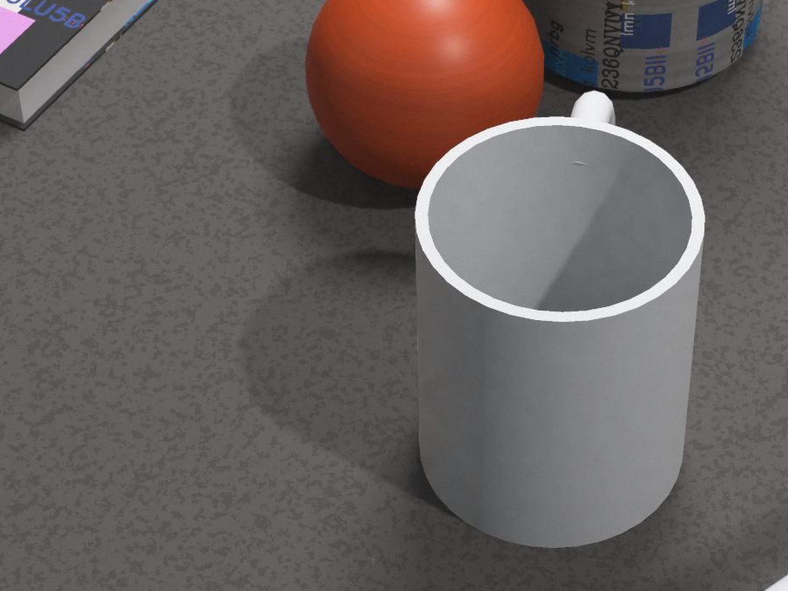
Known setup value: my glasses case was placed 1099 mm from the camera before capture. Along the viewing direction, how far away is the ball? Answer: approx. 683 mm
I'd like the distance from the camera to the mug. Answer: approx. 598 mm
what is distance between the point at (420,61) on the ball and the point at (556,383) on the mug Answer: approx. 123 mm
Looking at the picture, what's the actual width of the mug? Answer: approx. 66 mm
